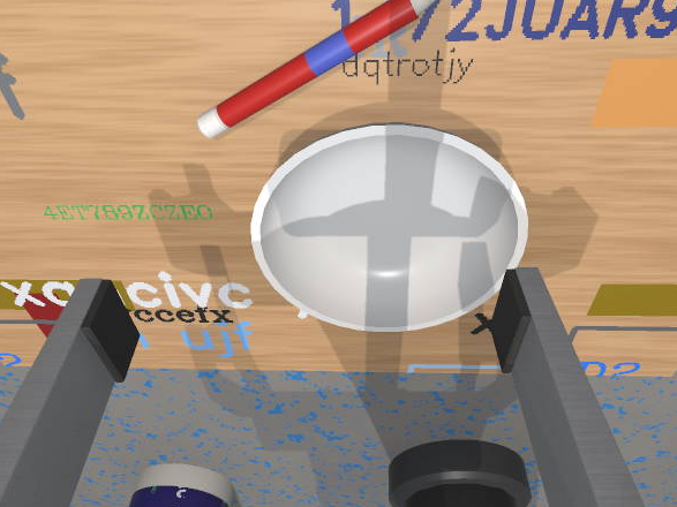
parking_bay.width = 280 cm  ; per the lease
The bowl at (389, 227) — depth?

17.9 cm

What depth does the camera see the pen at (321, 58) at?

13.5 cm

